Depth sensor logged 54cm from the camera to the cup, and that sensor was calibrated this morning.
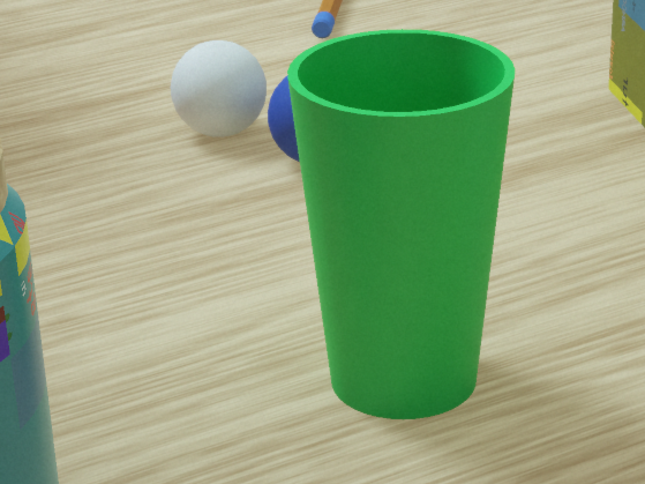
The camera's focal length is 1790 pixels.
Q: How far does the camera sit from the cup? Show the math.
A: Distance = 54.0 cm (given)
So the depth is 54.0 cm.
